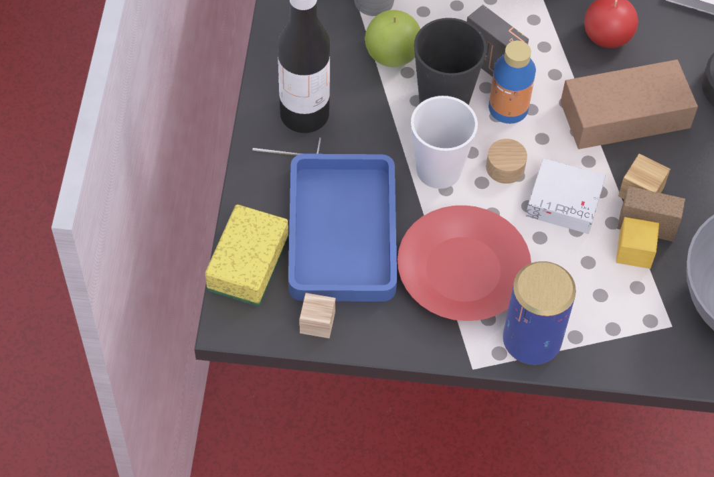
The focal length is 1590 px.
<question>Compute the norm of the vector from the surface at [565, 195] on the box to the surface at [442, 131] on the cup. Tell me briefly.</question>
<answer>Just about 16 centimetres.</answer>
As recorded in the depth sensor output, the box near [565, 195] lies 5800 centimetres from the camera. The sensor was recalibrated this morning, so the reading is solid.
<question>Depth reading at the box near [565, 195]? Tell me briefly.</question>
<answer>That 5800 centimetres doesn't fit this picture. I'd estimate 185 centimetres.</answer>
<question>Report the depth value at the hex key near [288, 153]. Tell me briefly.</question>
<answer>190 centimetres.</answer>
